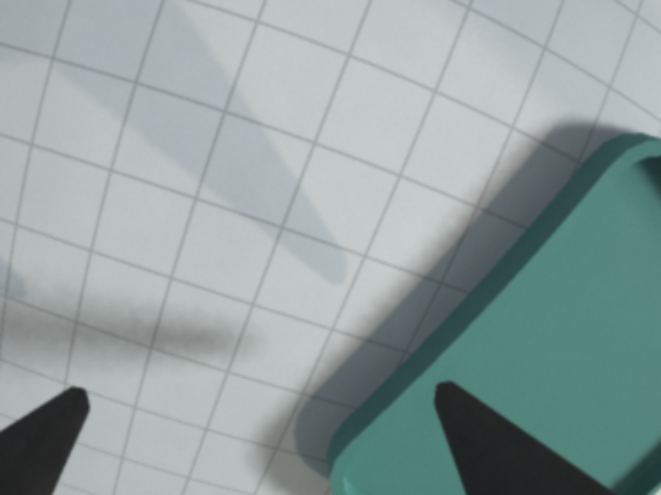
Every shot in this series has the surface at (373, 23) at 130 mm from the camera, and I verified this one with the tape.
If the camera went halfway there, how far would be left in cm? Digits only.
6.5
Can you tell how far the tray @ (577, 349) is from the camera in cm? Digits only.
16.7
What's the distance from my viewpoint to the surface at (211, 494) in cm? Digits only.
17.9
